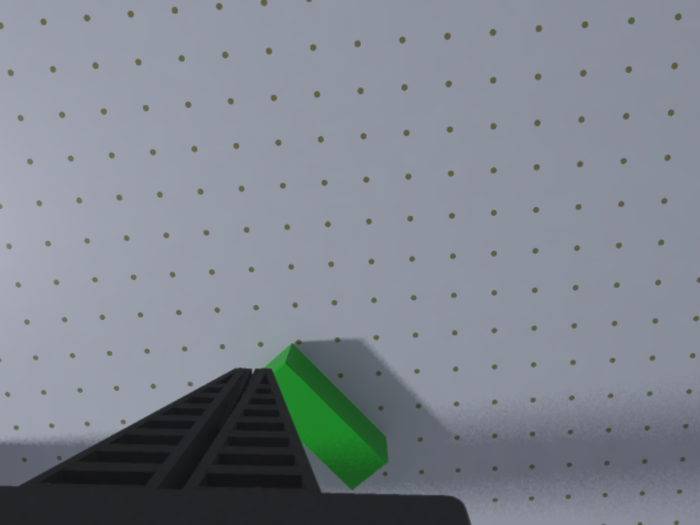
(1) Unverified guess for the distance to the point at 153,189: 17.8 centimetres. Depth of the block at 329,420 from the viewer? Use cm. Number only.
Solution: 28.8
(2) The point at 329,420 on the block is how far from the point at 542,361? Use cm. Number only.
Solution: 14.7
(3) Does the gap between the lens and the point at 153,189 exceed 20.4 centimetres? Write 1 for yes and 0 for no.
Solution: 1
